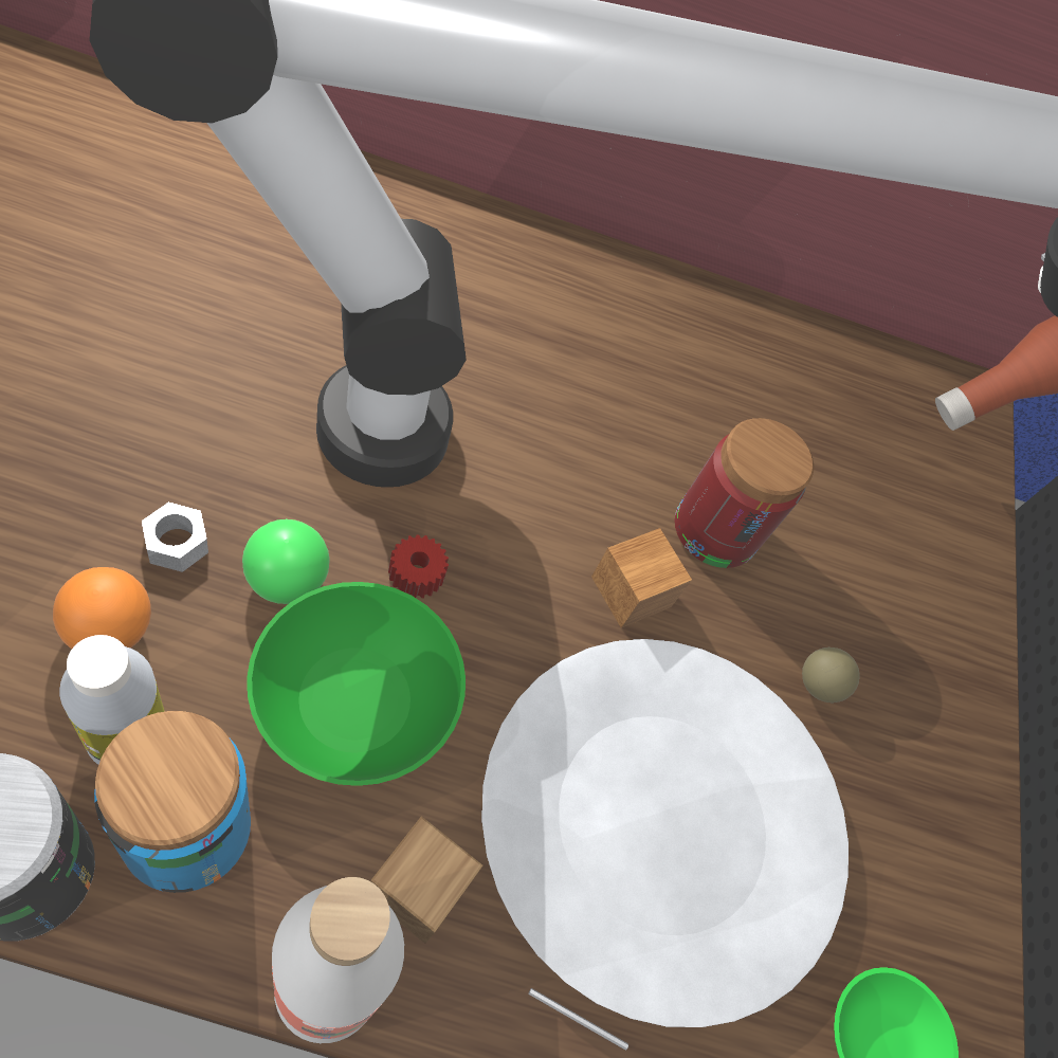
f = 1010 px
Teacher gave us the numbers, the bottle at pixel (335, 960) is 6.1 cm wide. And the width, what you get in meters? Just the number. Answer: 0.061
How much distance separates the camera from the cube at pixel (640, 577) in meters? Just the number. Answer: 0.707
